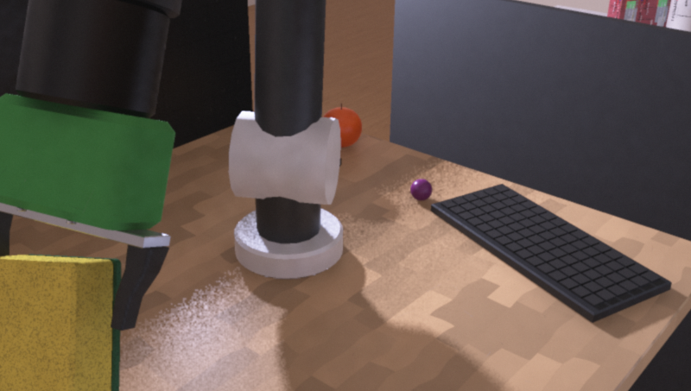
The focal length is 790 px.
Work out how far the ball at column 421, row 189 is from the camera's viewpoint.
Around 1121 mm.
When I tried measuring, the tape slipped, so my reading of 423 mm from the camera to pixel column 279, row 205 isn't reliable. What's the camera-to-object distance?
Around 938 mm.
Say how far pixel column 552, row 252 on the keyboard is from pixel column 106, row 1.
Around 727 mm.
